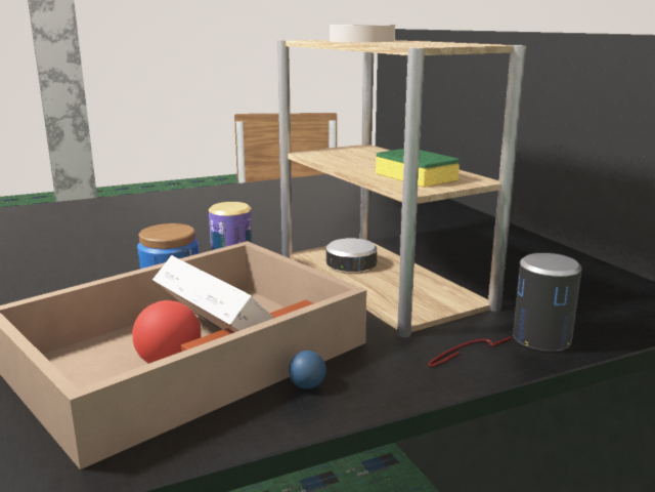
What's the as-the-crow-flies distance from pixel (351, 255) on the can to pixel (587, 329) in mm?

368 mm

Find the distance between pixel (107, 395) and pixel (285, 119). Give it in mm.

590 mm

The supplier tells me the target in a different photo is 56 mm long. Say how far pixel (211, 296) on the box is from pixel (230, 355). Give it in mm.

101 mm

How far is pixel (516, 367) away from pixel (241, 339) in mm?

338 mm

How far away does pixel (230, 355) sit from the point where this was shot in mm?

704 mm

